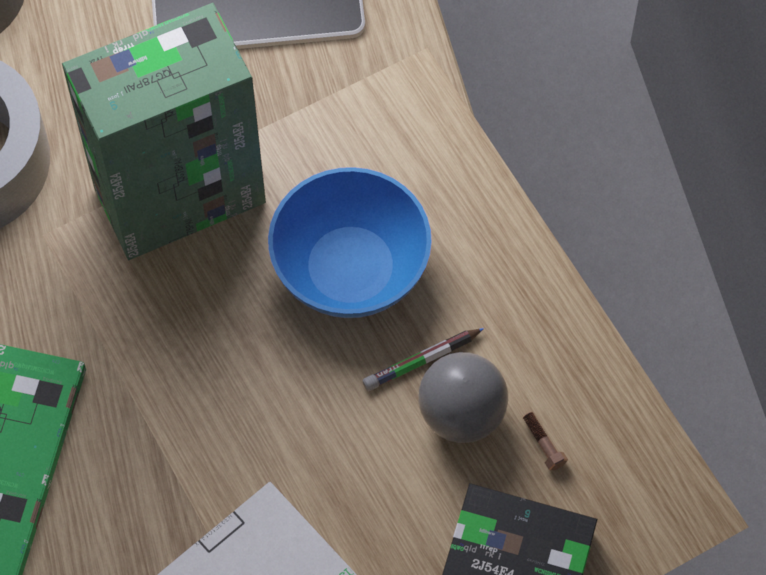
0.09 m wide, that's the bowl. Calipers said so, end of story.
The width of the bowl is 0.09 m.
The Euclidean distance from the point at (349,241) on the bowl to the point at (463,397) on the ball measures 0.14 m.
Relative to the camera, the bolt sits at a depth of 1.16 m.
